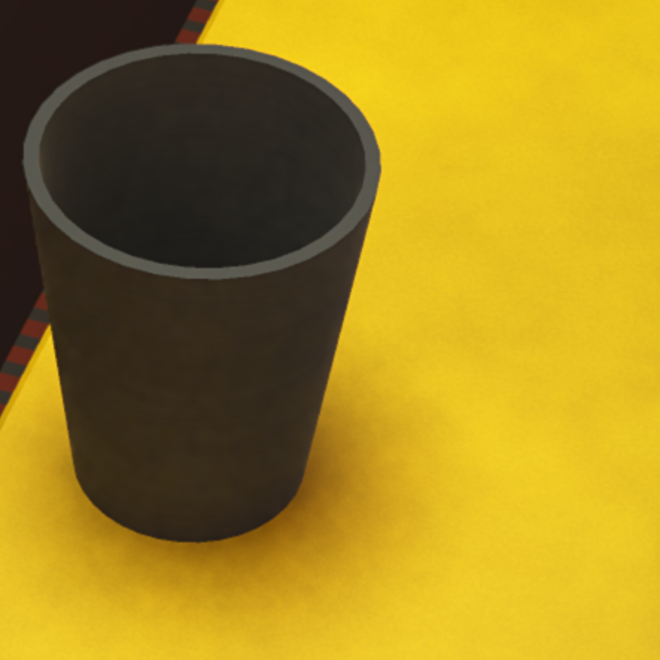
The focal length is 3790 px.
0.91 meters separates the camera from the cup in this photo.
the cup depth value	0.91 meters
